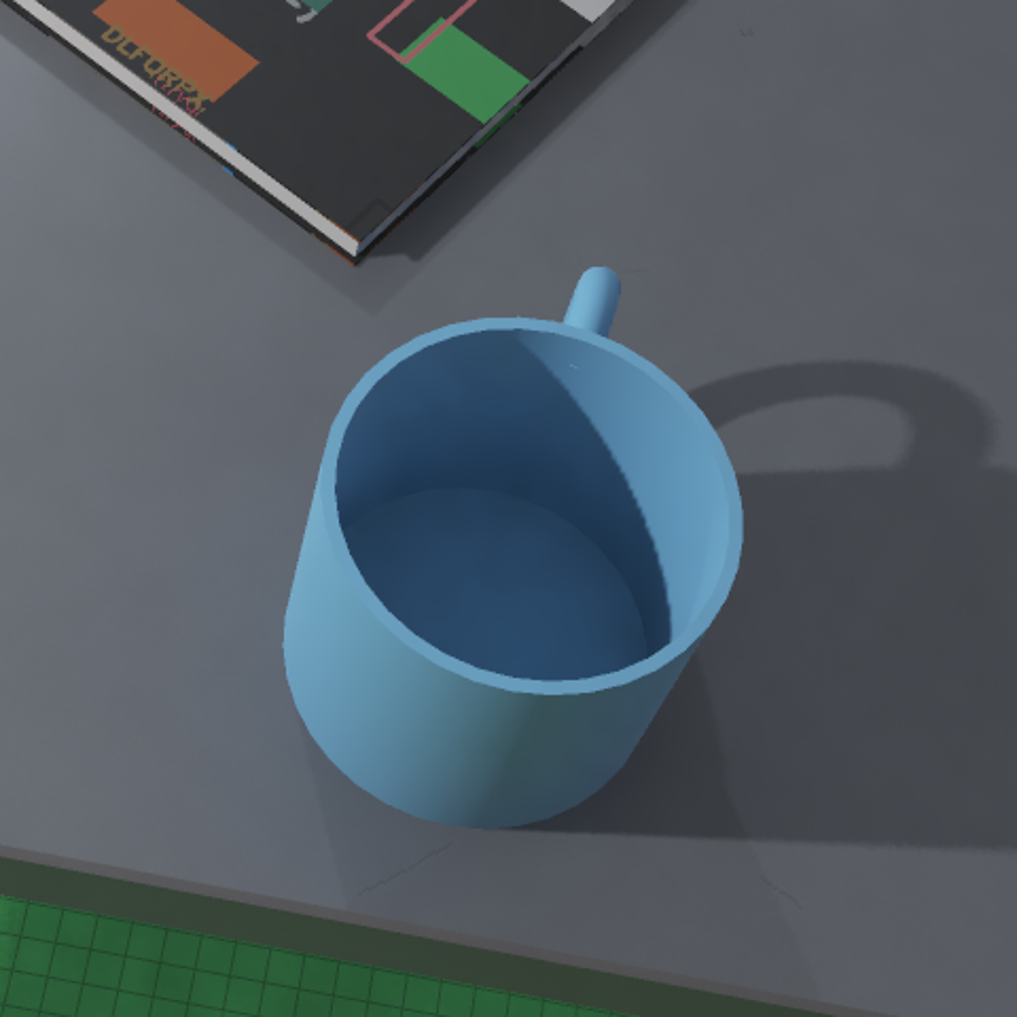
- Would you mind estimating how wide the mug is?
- For the mug, the width is 4.5 inches.
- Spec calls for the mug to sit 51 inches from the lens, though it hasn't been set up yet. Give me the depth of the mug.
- Measured from the camera, the mug is 21.5 inches away.
